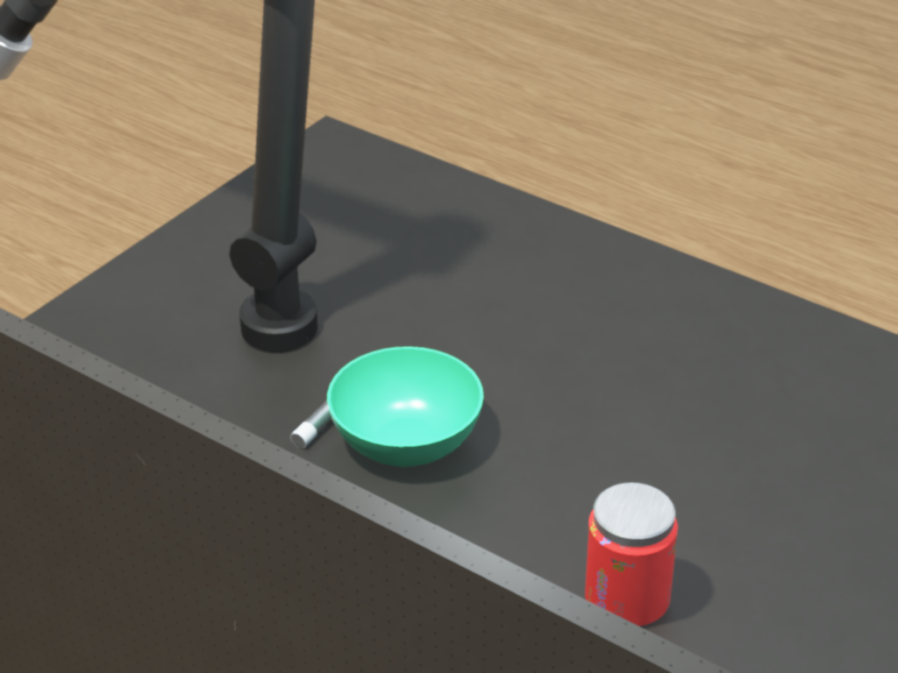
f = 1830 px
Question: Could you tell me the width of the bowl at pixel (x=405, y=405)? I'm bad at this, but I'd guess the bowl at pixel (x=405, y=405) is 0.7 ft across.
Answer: 0.5 ft

